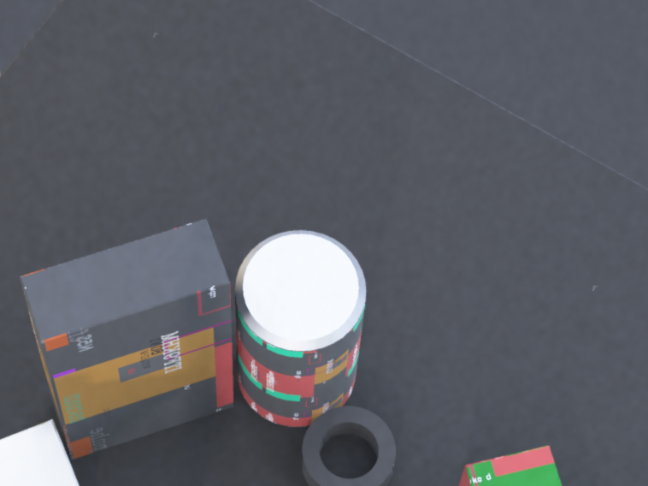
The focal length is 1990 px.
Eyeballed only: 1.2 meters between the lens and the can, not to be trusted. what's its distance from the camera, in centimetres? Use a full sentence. Along the camera's viewing axis, the can is 99cm out.
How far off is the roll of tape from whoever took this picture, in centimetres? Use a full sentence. The roll of tape sits 108.2cm from the camera.
